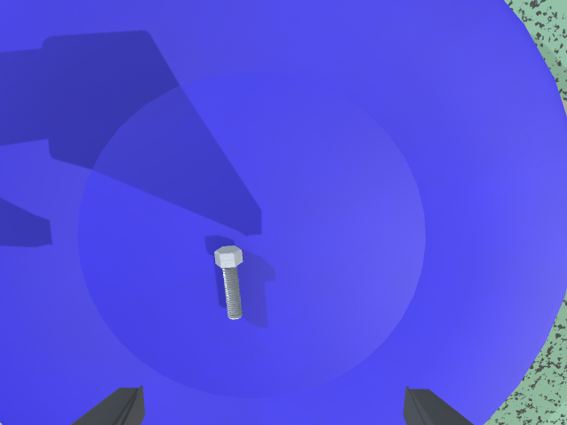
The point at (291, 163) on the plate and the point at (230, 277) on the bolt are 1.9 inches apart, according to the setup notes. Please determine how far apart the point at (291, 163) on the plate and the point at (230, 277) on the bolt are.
1.9 inches.
